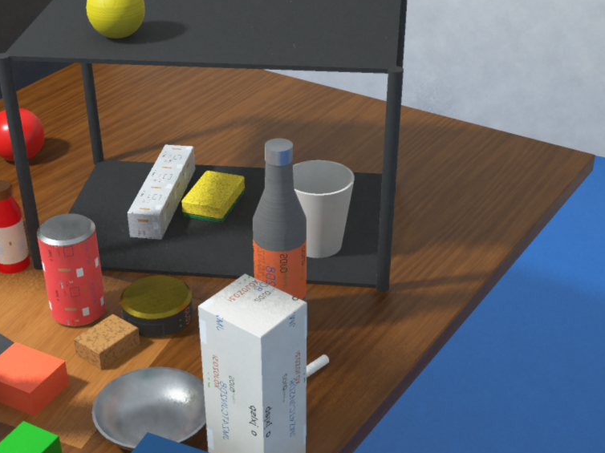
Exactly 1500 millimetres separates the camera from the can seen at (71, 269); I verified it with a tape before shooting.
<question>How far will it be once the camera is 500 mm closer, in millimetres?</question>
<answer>1000 mm</answer>
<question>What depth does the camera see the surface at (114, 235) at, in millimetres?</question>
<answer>1781 mm</answer>
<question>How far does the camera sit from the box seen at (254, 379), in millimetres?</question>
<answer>1174 mm</answer>
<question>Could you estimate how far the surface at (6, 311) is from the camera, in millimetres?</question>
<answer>1598 mm</answer>
